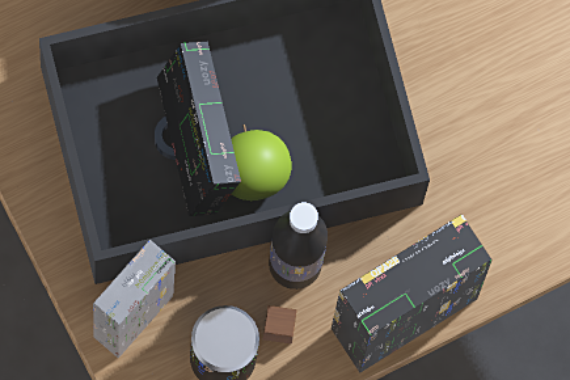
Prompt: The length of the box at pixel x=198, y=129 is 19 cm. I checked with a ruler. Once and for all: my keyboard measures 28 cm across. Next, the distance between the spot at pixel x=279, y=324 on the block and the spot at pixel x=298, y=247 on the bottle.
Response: about 14 cm

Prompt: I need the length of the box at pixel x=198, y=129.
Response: 19 cm

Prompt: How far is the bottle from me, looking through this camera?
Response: about 498 cm

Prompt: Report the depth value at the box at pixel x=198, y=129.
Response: about 507 cm

